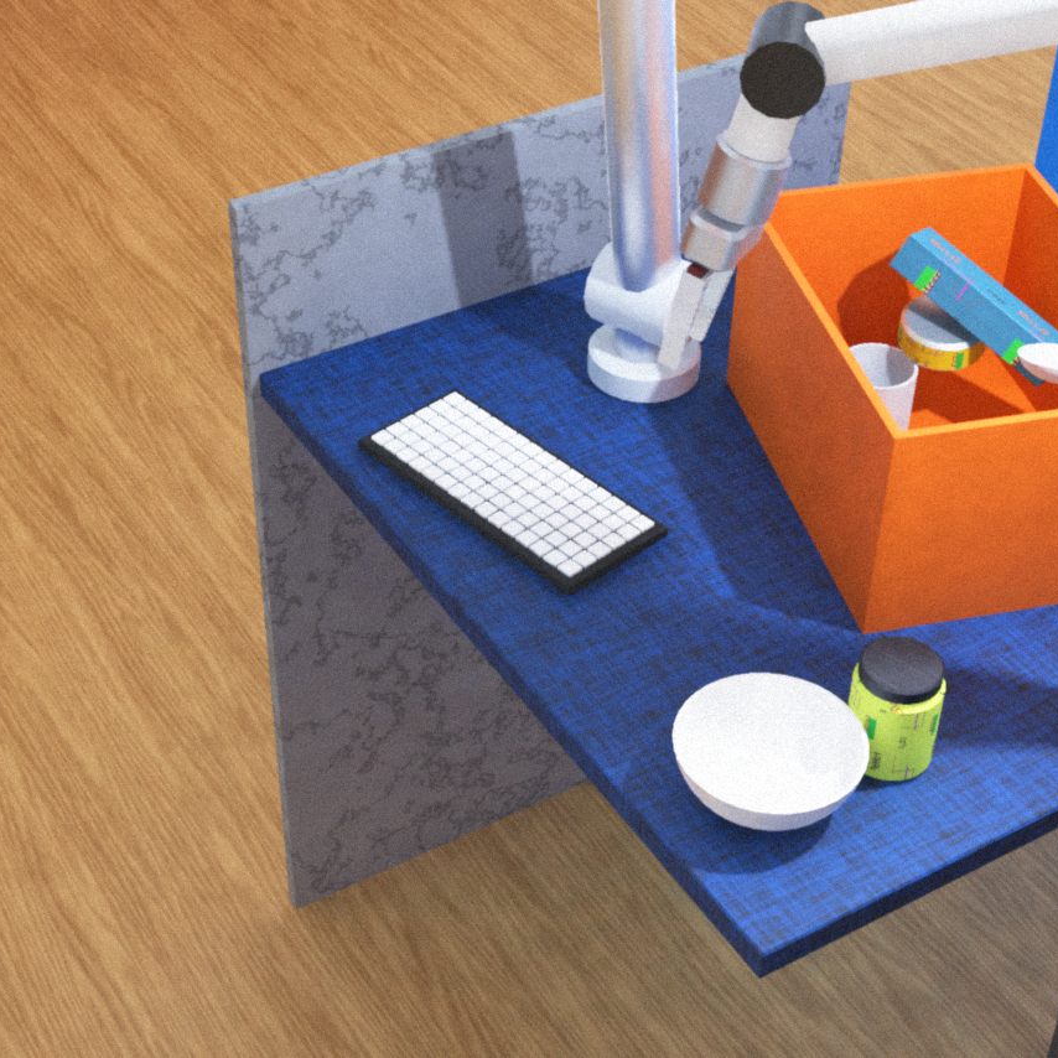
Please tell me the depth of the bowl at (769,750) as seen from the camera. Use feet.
5.7
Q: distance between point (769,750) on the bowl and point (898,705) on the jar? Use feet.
0.4
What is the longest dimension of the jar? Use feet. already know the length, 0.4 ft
0.4
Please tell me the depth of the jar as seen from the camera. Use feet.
5.5
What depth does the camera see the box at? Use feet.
6.6
